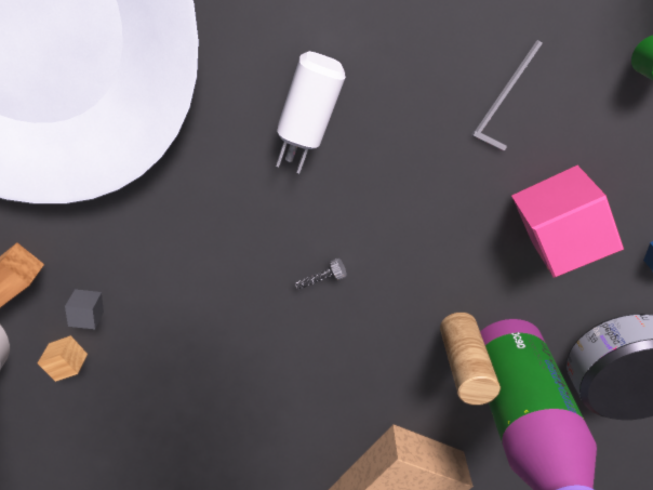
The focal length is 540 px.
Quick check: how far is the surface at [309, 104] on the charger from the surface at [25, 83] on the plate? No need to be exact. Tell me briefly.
roughly 0.17 metres
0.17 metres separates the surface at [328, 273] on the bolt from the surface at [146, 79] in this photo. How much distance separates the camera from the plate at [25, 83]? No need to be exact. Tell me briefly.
0.3 metres from the camera.
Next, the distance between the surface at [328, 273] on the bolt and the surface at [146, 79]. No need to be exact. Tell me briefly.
0.17 metres
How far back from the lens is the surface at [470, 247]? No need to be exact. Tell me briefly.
It's 0.38 metres away.
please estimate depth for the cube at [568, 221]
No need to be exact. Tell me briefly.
Depth: 0.32 metres.
